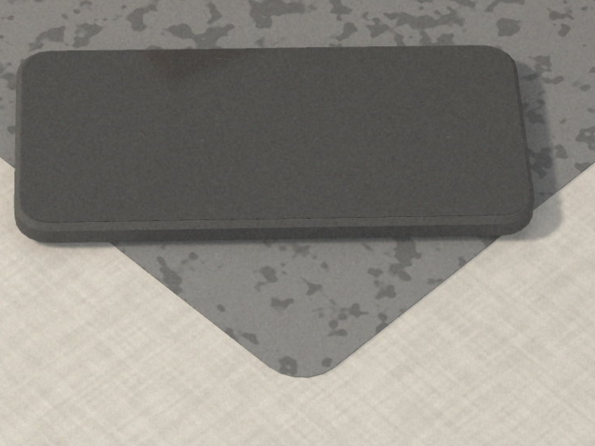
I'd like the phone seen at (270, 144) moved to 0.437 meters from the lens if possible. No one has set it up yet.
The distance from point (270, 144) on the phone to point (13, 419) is 0.119 meters.
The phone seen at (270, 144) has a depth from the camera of 0.881 meters.
